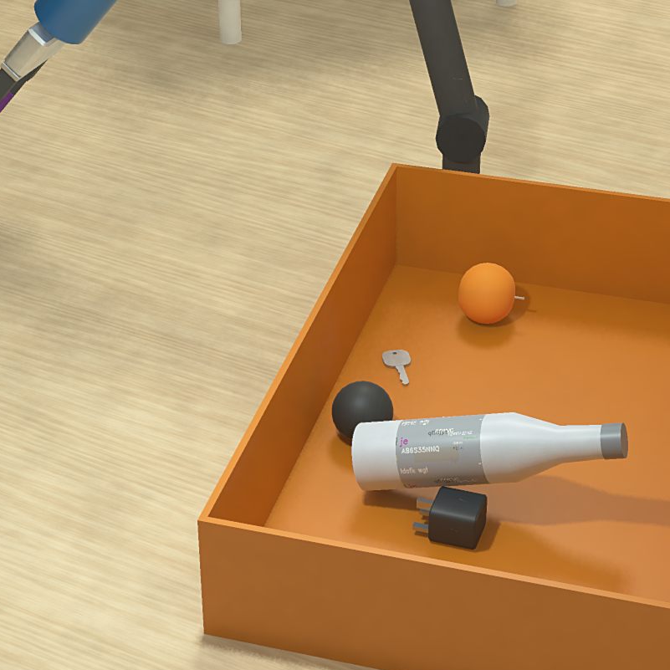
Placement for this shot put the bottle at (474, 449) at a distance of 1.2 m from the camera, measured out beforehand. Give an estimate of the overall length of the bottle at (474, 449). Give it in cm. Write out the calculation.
Depth ≈ 120.0 cm (your figure)
Edge pixels: (352, 457), (627, 440)
Size in the image = √((627 − 352)² + (457 − 440)²) = 276 px
Focal length ≈ 1900 px
True size = depth × size in the image / focal length = 120.0 × 276 / 1900 = 17.4 cm
